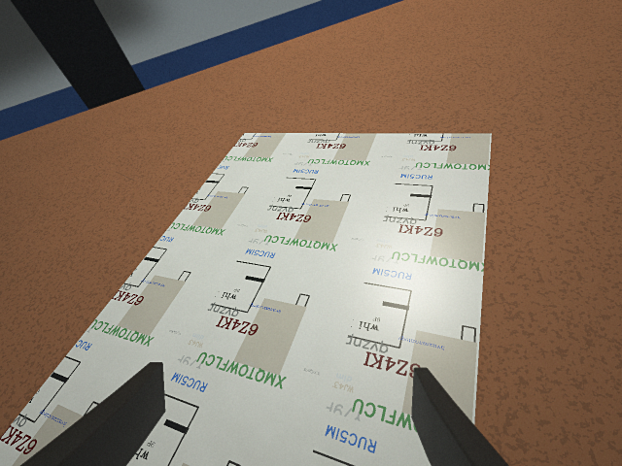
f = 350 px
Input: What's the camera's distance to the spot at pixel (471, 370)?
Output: 0.15 m
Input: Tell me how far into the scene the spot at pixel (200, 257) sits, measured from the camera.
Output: 0.23 m
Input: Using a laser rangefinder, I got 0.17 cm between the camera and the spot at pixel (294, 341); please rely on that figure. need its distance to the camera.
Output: That 0.17 cm doesn't fit this picture. I'd estimate 0.17 m.
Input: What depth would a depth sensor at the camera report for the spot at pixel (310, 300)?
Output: 0.19 m
